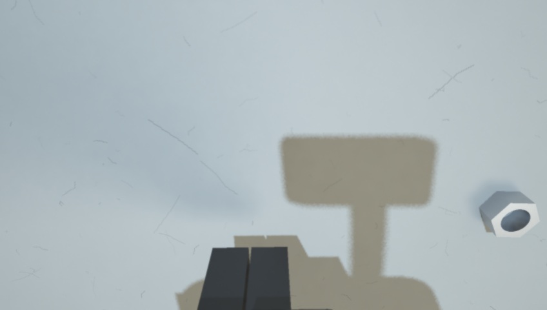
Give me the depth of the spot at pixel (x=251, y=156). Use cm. 12.1 centimetres
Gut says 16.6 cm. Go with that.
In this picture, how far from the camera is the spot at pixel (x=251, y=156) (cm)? 12.1 centimetres
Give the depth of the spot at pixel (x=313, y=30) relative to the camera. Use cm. 10 centimetres
